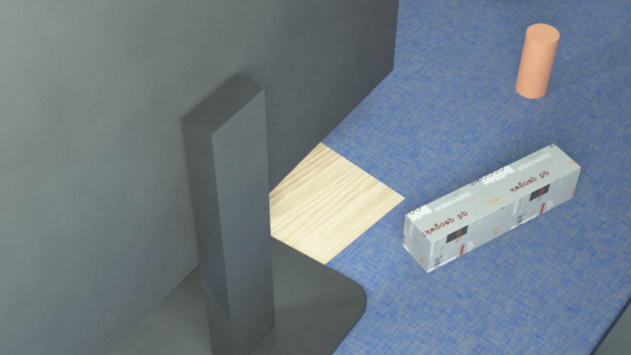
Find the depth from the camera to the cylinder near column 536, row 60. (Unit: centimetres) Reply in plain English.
99 cm or so.

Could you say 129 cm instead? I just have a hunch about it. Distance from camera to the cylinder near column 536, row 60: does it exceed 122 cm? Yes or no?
No

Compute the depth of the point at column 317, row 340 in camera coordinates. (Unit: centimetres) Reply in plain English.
Its depth is about 79 cm.

